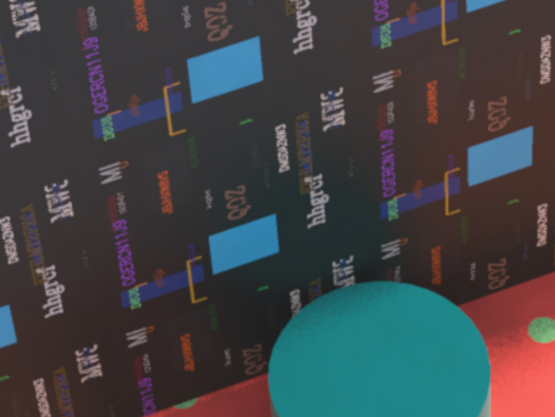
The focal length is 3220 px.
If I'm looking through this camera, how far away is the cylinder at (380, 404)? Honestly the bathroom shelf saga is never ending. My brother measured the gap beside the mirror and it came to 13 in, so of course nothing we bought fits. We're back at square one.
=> The cylinder at (380, 404) has a depth from the camera of 29.4 in.
